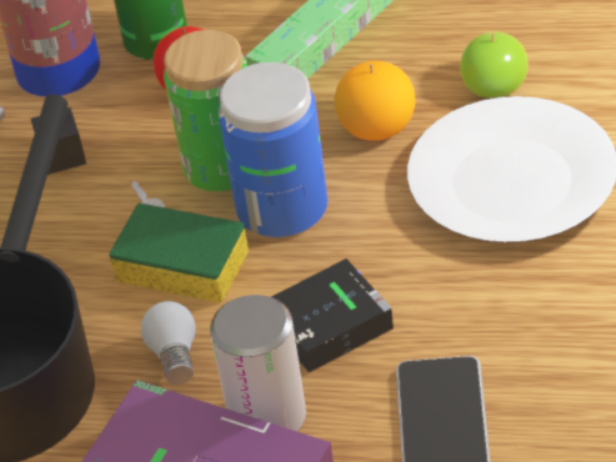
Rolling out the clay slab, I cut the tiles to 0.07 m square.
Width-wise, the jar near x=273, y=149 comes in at 0.08 m.
